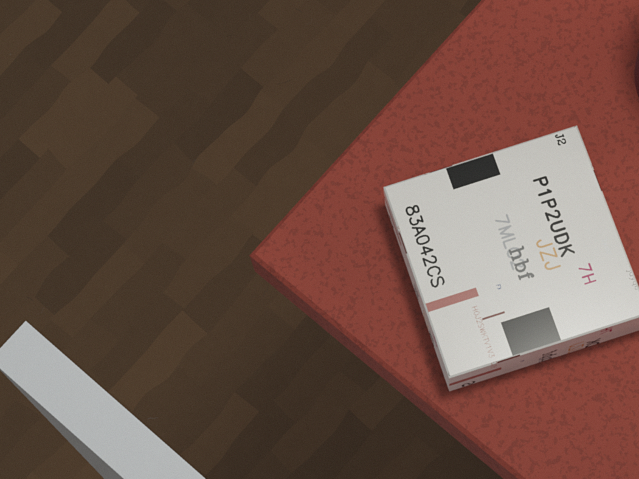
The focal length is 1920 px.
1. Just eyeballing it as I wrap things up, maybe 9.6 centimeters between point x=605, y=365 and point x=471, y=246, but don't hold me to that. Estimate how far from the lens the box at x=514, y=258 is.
Approximately 84.6 centimeters.
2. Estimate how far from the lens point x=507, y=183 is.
Approximately 85.6 centimeters.
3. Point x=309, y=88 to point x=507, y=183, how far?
Approximately 77.5 centimeters.
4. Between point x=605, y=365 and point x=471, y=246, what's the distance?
Approximately 8.1 centimeters.
